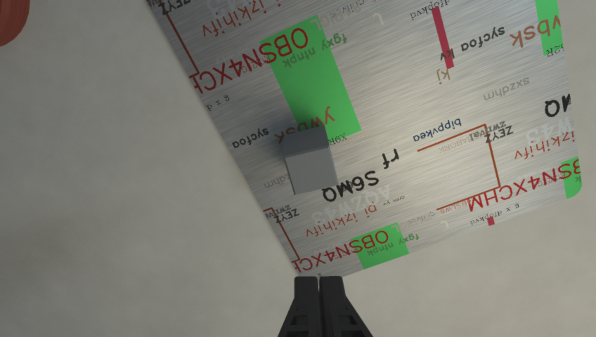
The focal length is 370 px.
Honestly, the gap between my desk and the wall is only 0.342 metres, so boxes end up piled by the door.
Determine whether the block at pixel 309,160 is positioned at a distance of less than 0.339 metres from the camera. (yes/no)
yes

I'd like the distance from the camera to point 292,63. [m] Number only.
0.273

